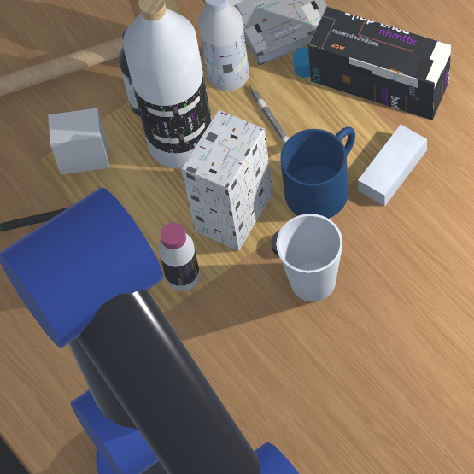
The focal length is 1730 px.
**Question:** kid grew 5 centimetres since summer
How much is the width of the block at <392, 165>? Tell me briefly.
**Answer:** About 5 centimetres across.

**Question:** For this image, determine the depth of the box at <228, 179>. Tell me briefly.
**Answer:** 205 centimetres, roughly.

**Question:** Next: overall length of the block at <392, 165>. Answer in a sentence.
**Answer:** I make the block at <392, 165> about 11 centimetres.

